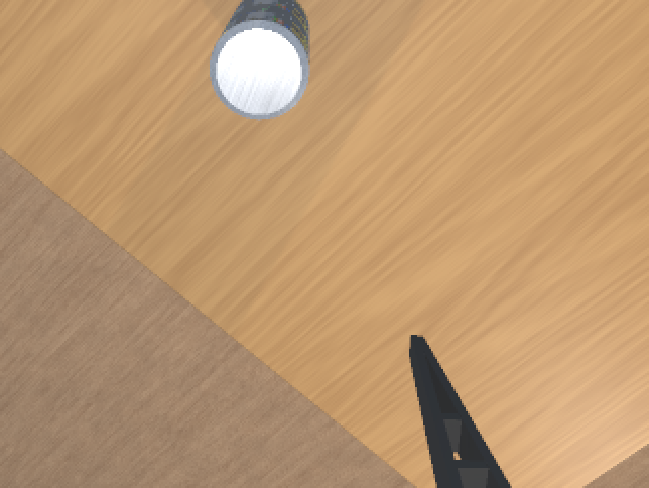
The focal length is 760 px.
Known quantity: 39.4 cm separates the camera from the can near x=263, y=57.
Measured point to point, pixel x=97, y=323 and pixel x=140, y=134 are 113.6 cm apart.
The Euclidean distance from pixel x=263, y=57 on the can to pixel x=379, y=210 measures 21.1 cm.
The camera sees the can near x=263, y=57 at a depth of 39.4 cm.
